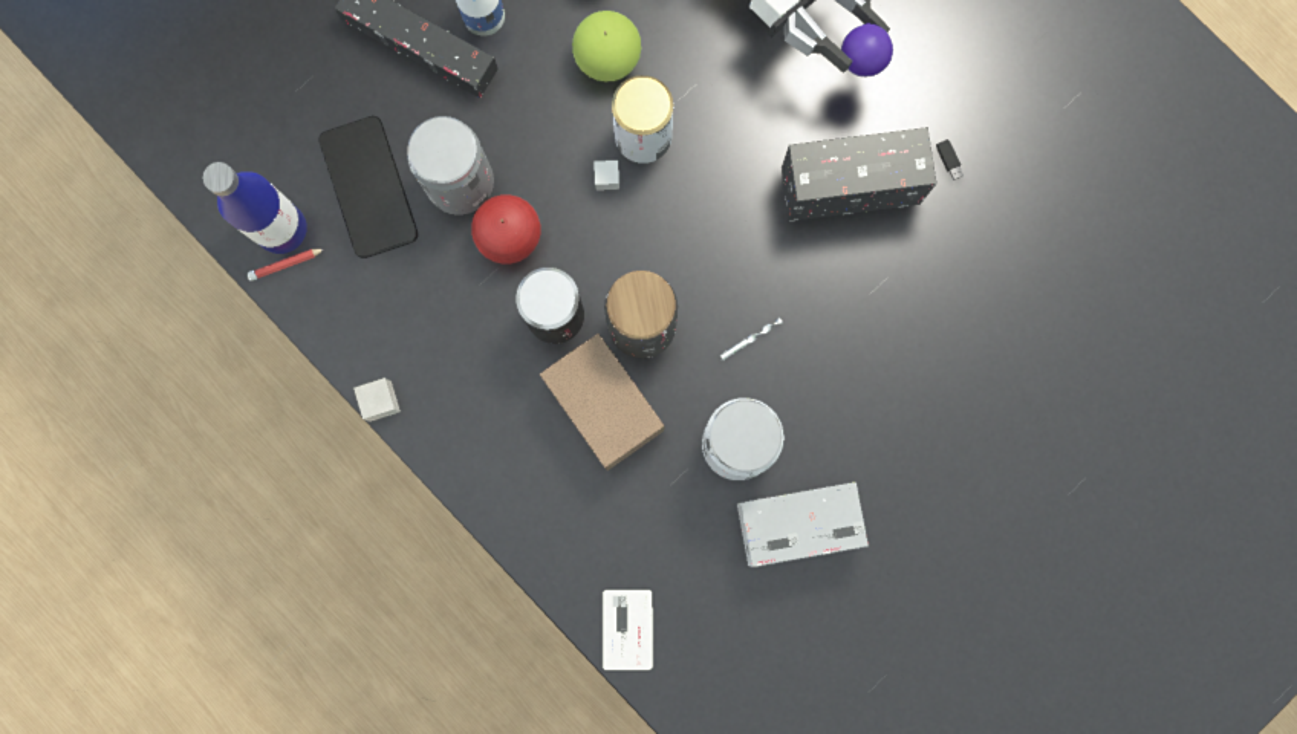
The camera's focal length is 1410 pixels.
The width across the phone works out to 0.07 m.
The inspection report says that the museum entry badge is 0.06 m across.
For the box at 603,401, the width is 0.08 m.
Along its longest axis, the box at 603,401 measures 0.13 m.
